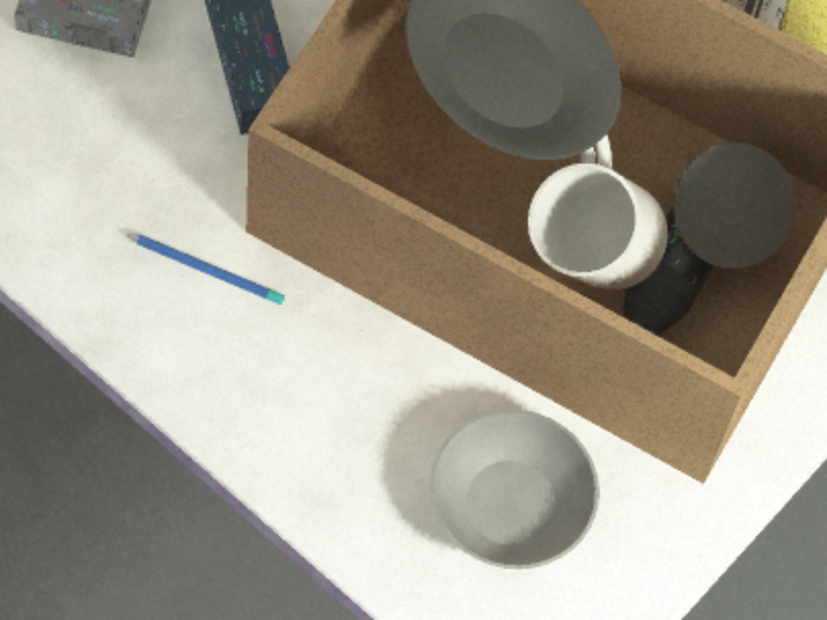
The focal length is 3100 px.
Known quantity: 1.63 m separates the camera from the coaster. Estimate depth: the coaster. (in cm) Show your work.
Distance from the camera = 163.0 cm (from the question)
So the depth is 163.0 cm.
